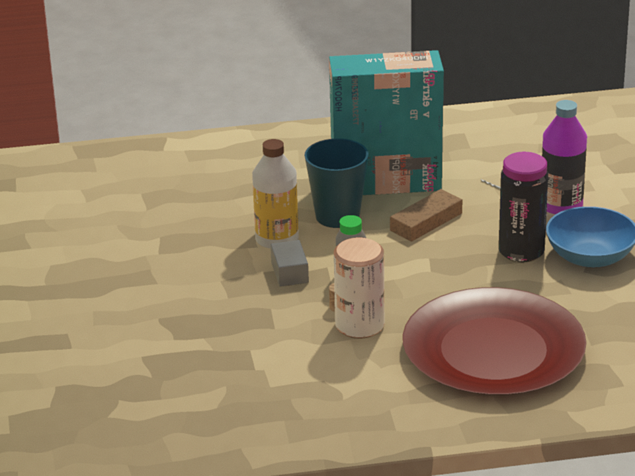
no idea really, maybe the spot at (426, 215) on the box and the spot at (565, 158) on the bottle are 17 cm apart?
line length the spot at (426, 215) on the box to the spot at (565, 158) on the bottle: 21 cm.
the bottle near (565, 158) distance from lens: 275 cm.
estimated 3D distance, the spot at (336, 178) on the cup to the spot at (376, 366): 34 cm.
